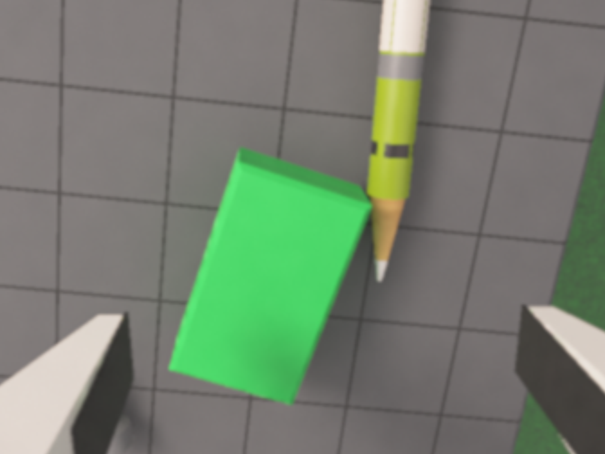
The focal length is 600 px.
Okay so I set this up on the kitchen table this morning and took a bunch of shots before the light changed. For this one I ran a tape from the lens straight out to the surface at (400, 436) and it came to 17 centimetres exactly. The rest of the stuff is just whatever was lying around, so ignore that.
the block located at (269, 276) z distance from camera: 13.1 centimetres
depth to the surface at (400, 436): 17 centimetres
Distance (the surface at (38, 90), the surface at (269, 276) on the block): 6.8 centimetres
